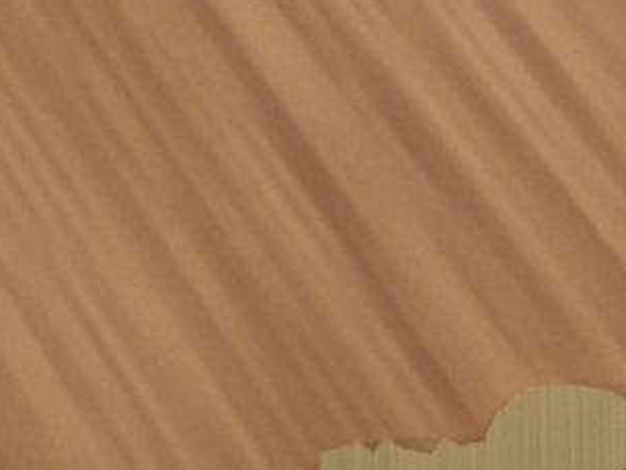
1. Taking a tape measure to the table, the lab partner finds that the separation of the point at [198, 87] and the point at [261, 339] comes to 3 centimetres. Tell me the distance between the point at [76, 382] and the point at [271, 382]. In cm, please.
About 2.1 centimetres.
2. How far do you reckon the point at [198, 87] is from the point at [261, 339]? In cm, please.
3 centimetres.
